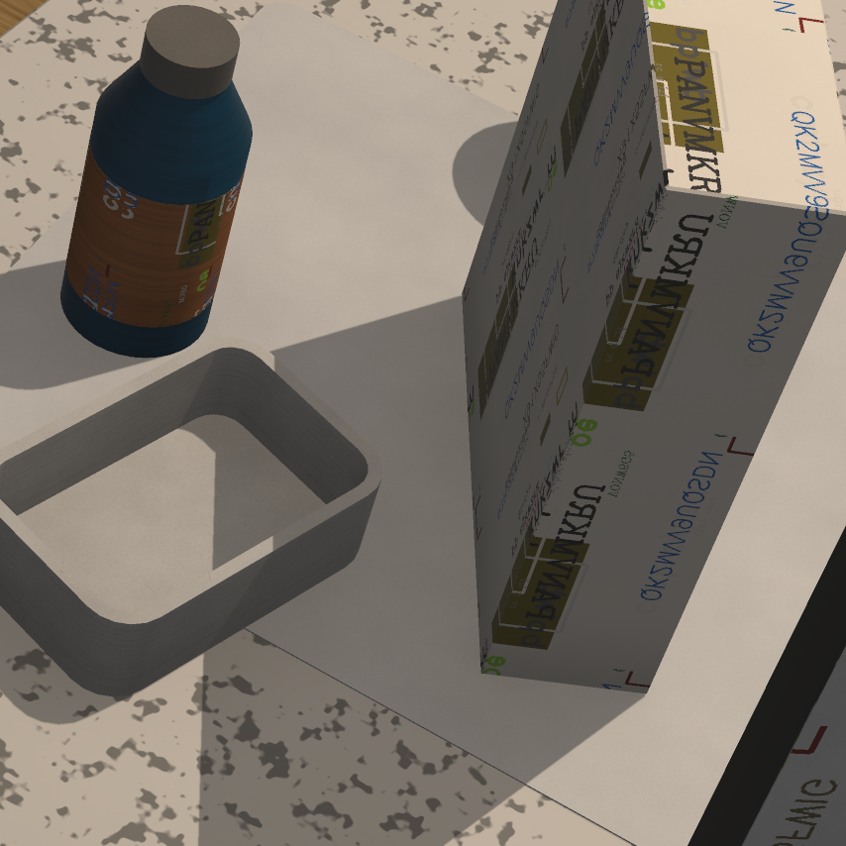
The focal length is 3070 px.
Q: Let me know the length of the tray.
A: 12.4 centimeters.
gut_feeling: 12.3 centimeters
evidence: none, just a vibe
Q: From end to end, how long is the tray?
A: 12.4 centimeters.
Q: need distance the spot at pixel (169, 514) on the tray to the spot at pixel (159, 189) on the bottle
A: 10.4 centimeters.
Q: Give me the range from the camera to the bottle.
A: 97.7 centimeters.
